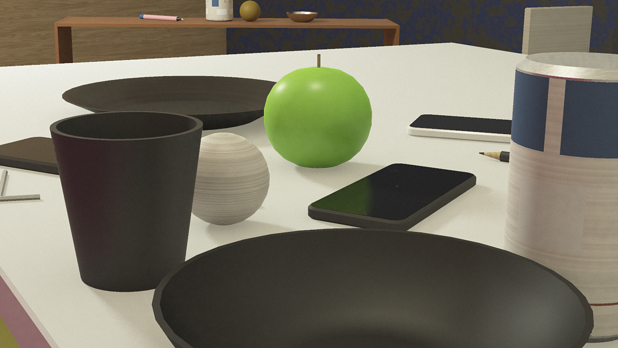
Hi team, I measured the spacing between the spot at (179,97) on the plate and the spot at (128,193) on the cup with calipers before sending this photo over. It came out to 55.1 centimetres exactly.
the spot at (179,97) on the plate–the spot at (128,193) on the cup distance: 55.1 centimetres
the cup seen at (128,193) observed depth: 44.2 centimetres
